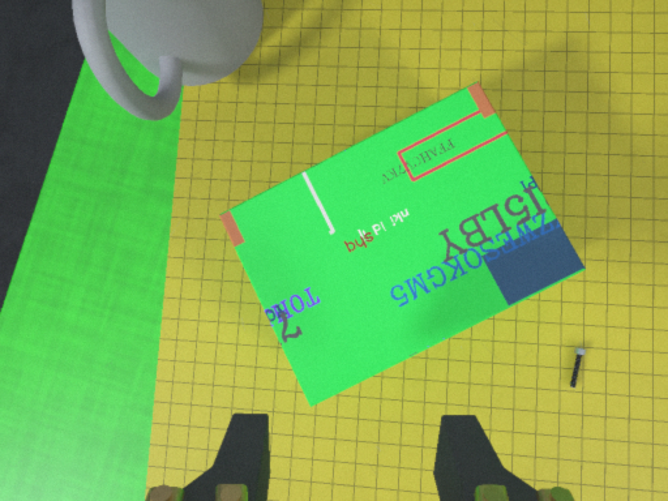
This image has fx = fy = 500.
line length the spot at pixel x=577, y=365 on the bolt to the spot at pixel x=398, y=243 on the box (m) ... 0.11
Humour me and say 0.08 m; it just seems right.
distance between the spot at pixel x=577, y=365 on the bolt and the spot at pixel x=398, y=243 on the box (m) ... 0.11
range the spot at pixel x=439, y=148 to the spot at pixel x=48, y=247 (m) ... 0.2
